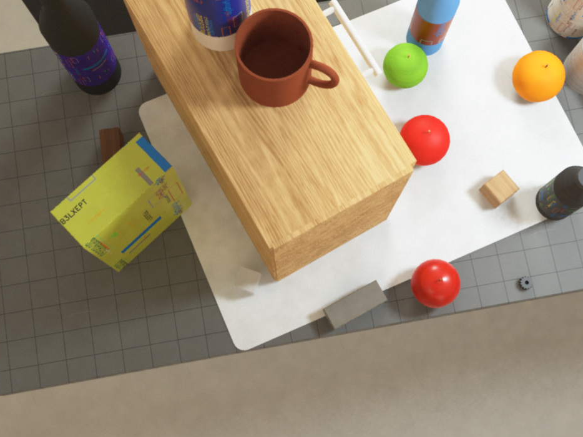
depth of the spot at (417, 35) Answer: Roughly 1241 mm
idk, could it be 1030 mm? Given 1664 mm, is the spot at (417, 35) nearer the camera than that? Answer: Yes
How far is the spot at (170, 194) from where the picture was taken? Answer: Roughly 1123 mm
